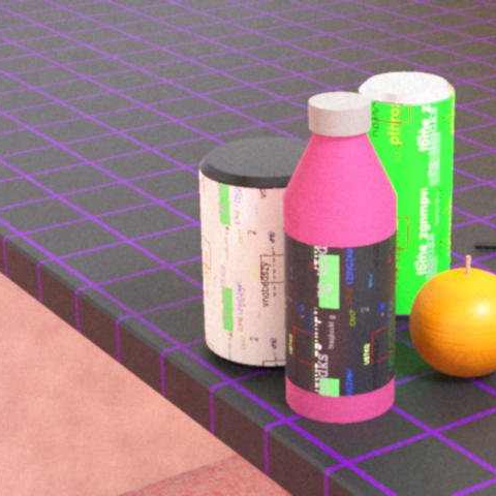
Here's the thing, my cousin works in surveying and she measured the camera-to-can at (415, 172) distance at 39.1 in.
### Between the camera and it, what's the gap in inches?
39.1

